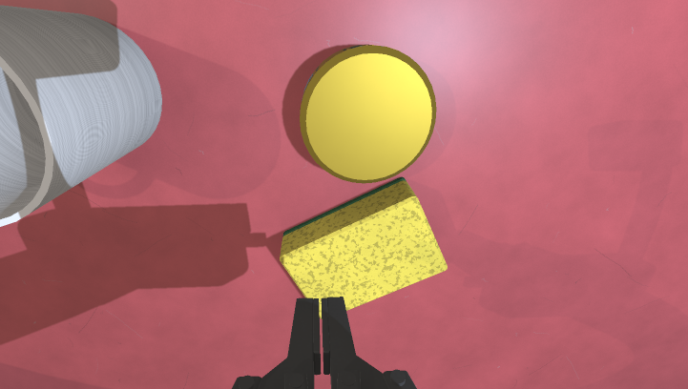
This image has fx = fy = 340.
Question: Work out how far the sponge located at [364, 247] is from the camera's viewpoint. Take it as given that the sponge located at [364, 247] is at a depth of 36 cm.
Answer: 36 cm from the camera.

